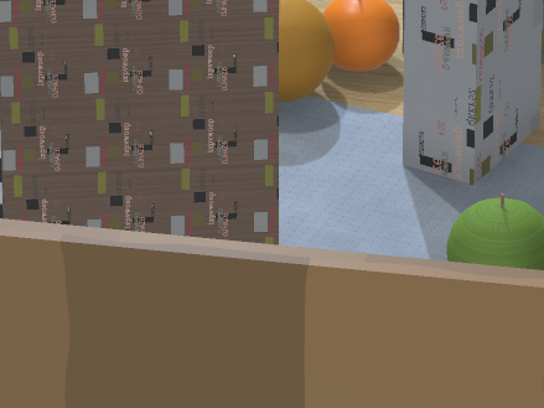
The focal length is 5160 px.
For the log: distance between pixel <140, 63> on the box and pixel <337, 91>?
They're about 0.41m apart.
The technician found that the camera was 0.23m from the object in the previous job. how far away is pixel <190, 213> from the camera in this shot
3.52m from the camera.
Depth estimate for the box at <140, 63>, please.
Estimated at 3.46m.
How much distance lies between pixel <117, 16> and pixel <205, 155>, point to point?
I get 0.12m.
